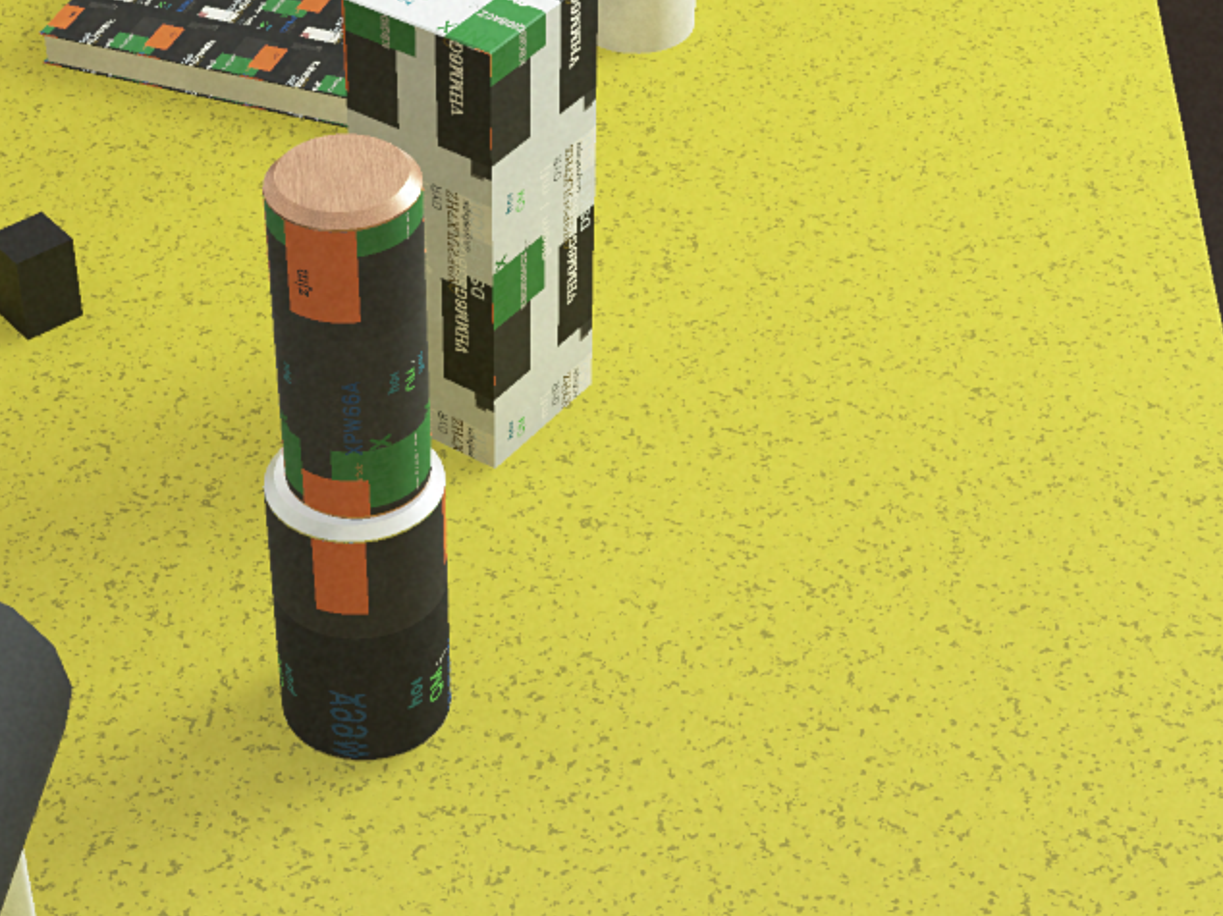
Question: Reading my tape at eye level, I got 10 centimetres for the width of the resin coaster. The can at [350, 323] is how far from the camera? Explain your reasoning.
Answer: Real span ≈ 5.1 cm
Edges: (274, 331), (426, 321)
Span in pixels = sqrt((426 - 274)^2 + (331 - 321)^2) = 152 px
Focal length ≈ 2770 px
Distance from the camera = focal length * real span / span in pixels = 2770 * 5.1 / 152 = 92.9 cm
